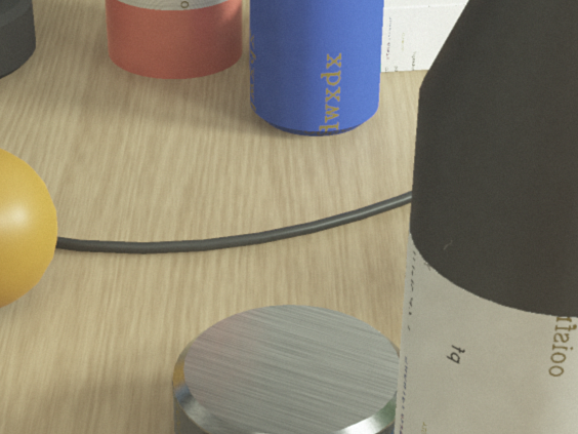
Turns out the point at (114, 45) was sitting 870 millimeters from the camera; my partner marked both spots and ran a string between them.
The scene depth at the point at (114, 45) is 870 millimeters.
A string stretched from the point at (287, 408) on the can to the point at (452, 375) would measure 154 millimeters.
